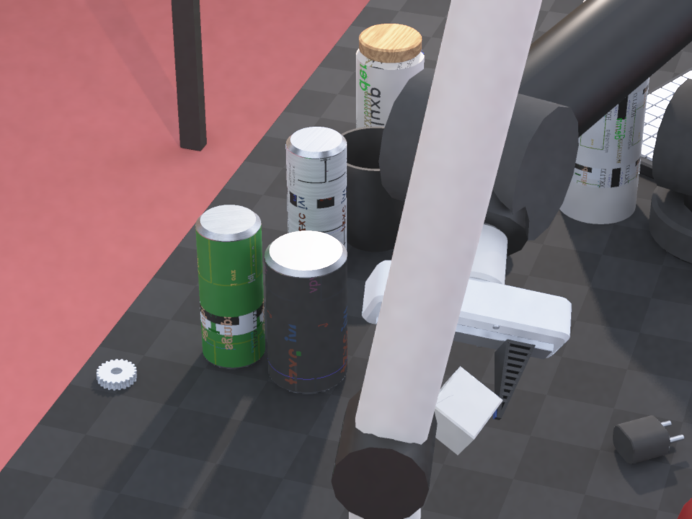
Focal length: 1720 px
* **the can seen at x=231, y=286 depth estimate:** 1.39 metres
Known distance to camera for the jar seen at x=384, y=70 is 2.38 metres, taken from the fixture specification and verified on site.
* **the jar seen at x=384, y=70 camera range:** 2.38 metres
